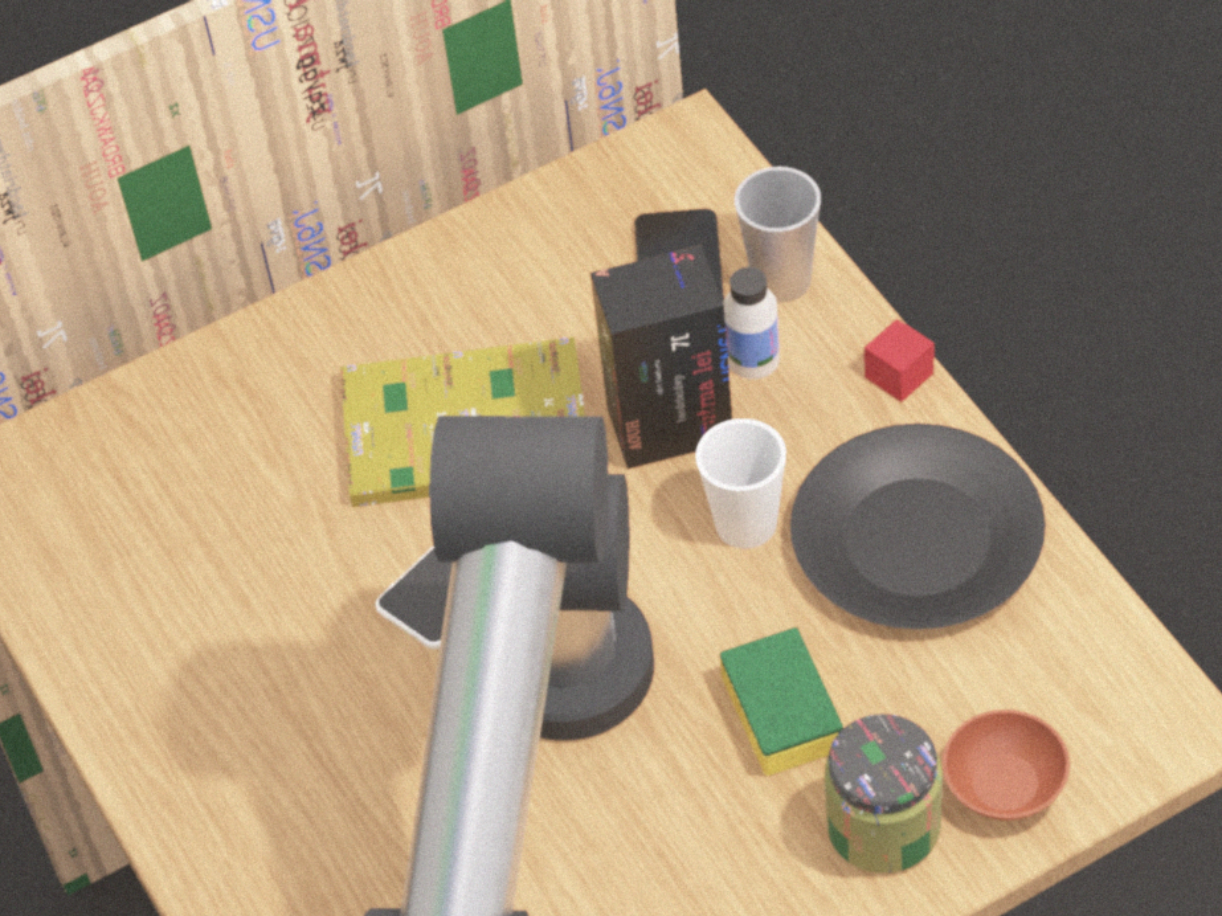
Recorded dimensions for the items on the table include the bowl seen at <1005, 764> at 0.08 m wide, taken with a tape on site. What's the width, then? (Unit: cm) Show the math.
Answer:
True size ~ 8.0 cm, as given
Answer: 8.0 cm
